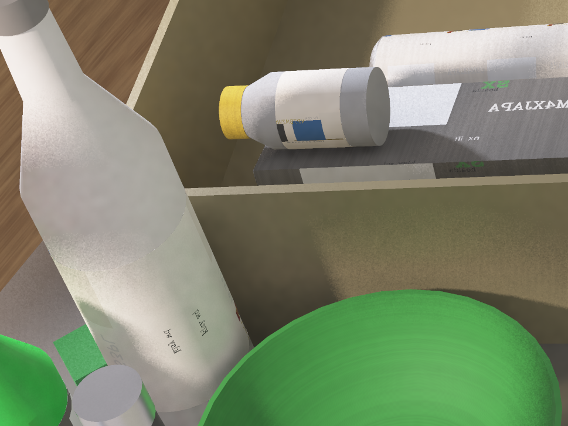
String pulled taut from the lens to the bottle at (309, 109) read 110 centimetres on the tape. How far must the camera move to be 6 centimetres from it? 104 centimetres
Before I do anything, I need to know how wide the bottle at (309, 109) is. 4.4 centimetres
